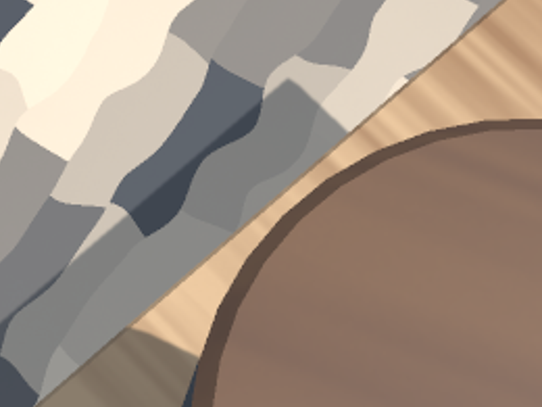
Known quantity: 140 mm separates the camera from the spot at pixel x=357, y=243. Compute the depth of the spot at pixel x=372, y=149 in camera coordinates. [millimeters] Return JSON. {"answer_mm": 267}
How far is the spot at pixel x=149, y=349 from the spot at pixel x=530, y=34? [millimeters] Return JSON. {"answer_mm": 70}
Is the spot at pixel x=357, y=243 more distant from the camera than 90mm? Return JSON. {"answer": true}
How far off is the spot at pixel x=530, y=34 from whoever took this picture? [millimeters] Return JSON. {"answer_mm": 274}
